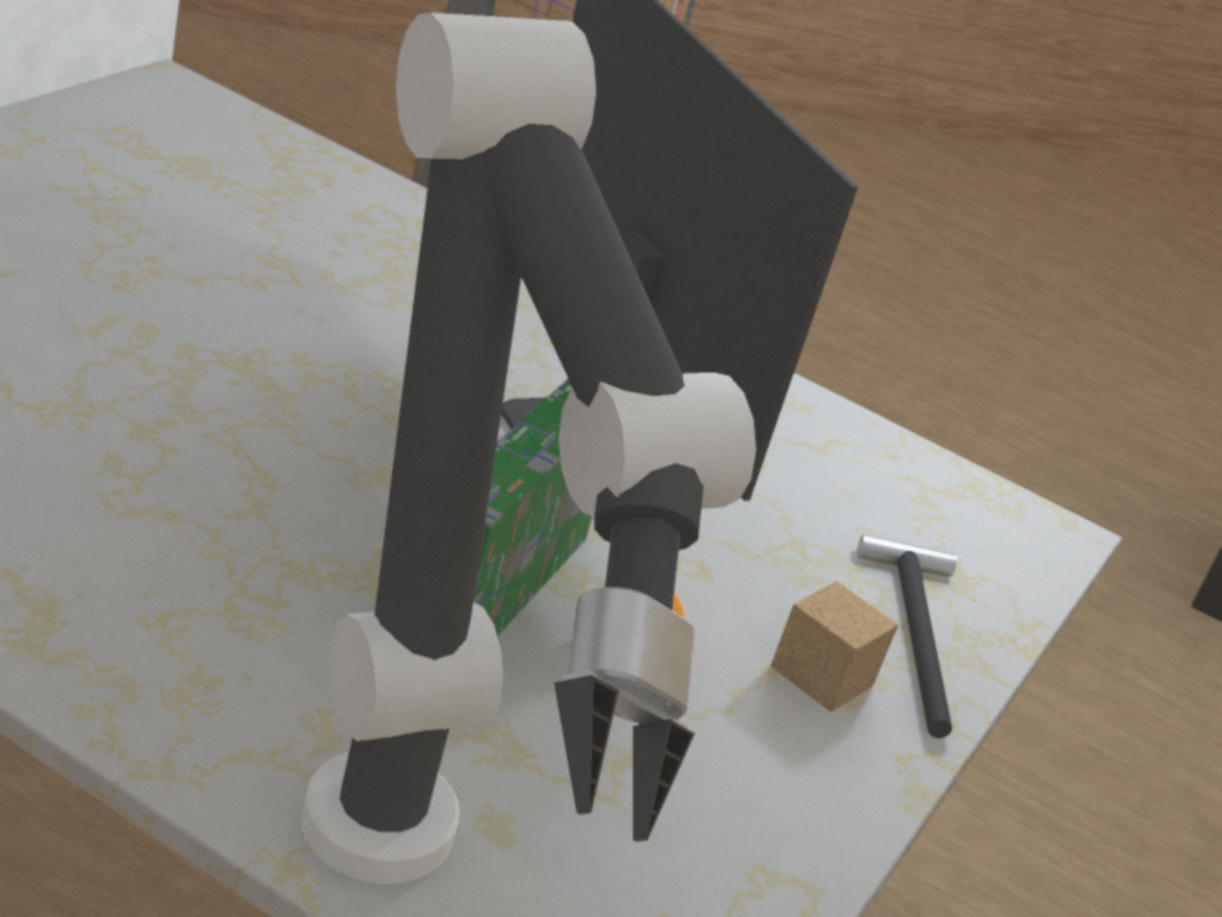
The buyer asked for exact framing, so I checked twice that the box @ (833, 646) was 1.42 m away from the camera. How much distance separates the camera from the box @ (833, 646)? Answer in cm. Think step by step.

Depth: about 142.0 cm (given)
No estimate is needed, so the answer is 142.0 cm.
